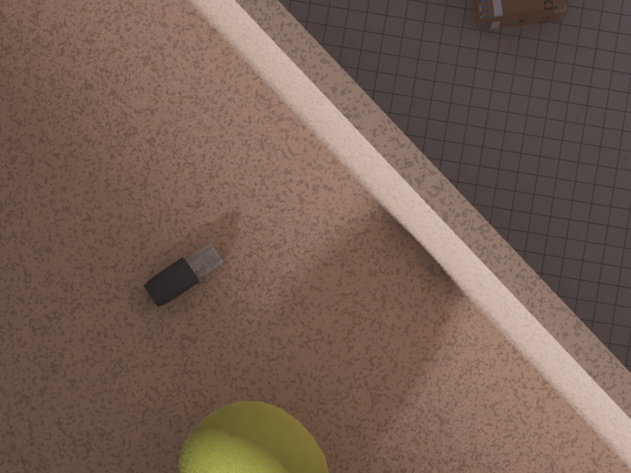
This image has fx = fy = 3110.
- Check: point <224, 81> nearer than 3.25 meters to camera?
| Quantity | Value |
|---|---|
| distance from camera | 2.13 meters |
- yep
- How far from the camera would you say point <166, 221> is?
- 2.12 meters
